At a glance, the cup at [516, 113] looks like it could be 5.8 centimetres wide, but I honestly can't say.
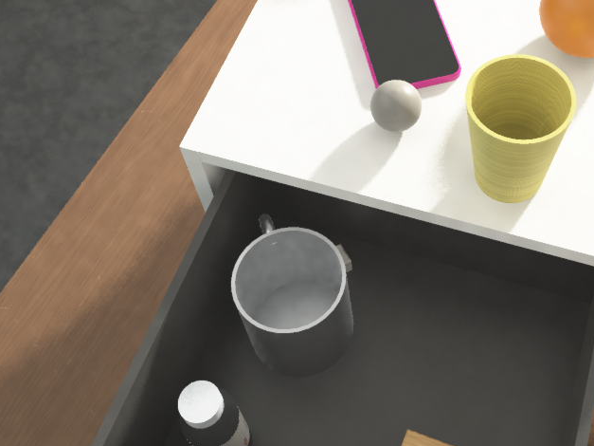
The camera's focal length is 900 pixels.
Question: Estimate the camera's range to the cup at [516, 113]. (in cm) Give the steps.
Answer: Physical size ≈ 7.1 cm
Edges: (470, 134), (569, 121)
Size in the image = sqrt((569 - 470)^2 + (134 - 121)^2) = 100 px
Distance = focal length * physical size / size in the image = 900 * 7.1 / 100 = 63.9 cm
